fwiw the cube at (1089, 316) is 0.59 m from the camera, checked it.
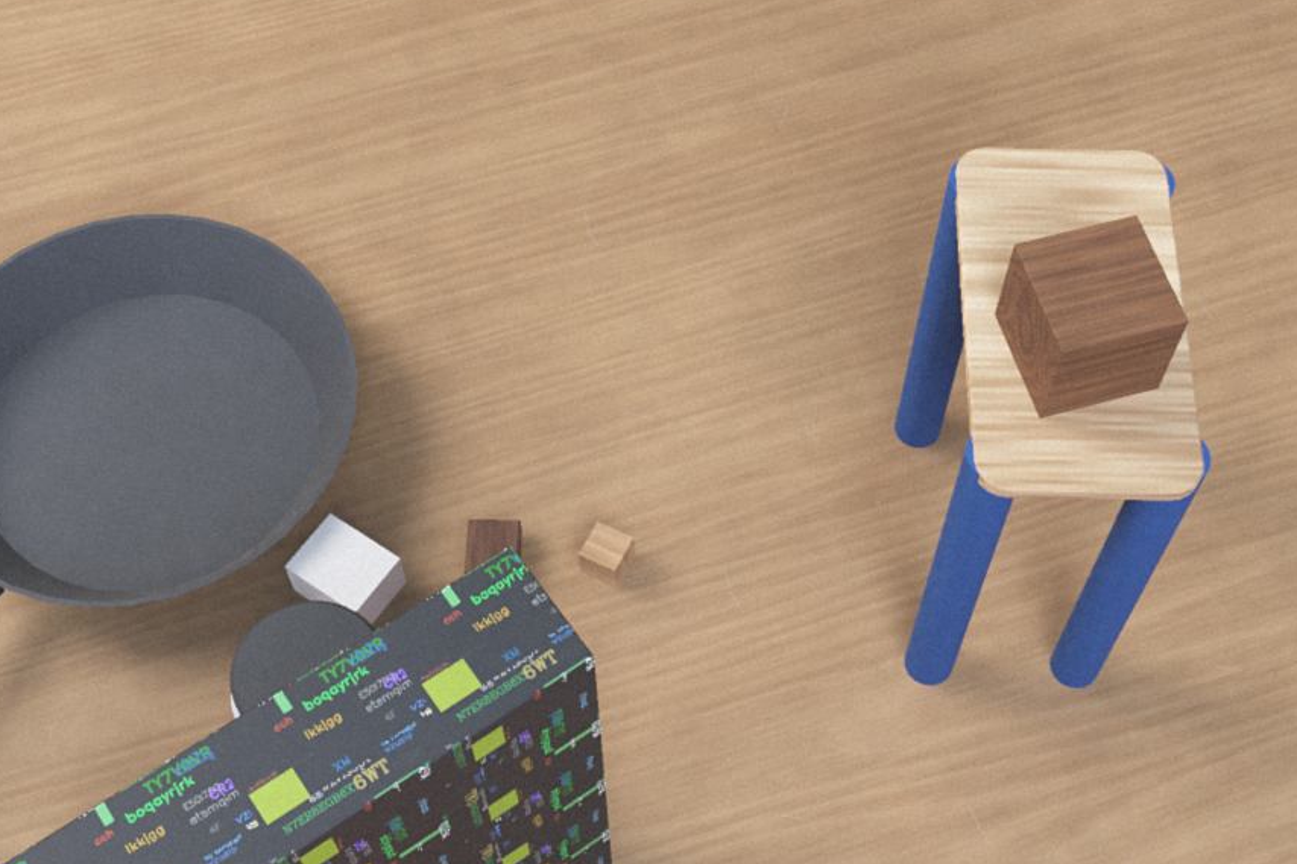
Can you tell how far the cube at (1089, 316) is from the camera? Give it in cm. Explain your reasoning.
Depth = 59.0 cm, as given
There's nothing to calculate: the depth is 59.0 cm.
